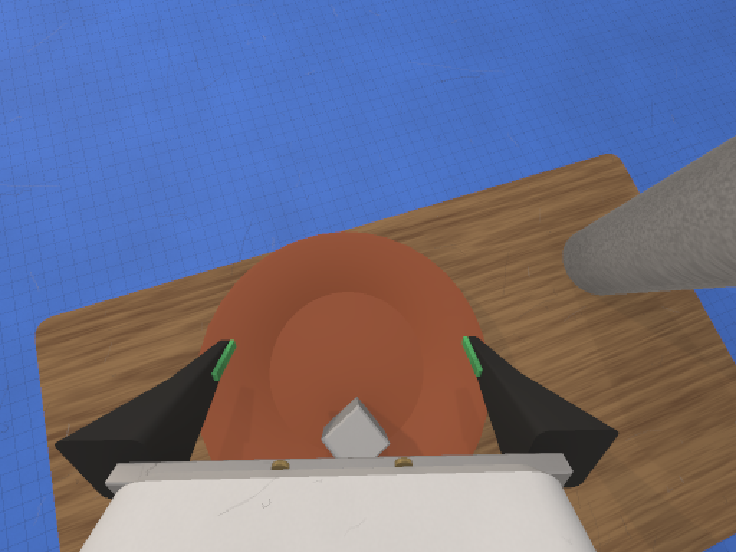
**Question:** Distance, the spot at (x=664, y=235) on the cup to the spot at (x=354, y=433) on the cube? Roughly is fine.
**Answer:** 17 centimetres

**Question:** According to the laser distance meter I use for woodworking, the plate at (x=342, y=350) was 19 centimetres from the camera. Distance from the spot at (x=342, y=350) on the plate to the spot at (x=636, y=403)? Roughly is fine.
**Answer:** 21 centimetres

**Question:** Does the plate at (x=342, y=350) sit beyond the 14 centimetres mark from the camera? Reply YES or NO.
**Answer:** YES

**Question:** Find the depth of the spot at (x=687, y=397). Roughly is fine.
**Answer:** 20 centimetres

